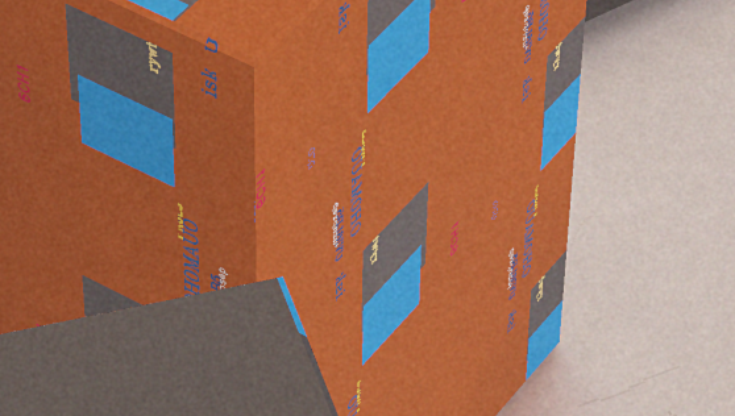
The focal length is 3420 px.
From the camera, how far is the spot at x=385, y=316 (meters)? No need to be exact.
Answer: 0.54m
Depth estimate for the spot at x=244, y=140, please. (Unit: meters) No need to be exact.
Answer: 0.48m
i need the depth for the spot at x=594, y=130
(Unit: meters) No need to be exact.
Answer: 0.66m
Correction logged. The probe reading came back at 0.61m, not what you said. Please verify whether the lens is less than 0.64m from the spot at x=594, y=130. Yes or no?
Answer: Yes
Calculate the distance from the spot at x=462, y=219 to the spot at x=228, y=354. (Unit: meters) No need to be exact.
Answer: 0.21m
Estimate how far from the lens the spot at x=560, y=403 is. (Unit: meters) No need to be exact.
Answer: 0.56m
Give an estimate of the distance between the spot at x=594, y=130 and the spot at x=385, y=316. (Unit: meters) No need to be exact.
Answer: 0.12m
